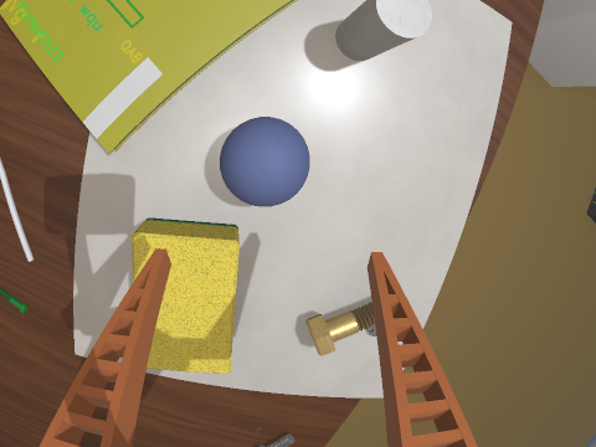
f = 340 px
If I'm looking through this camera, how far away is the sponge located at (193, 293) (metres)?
0.214 m
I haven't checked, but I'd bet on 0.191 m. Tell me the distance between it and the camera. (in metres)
0.214 m
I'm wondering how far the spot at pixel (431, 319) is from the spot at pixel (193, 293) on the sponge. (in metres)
1.191 m
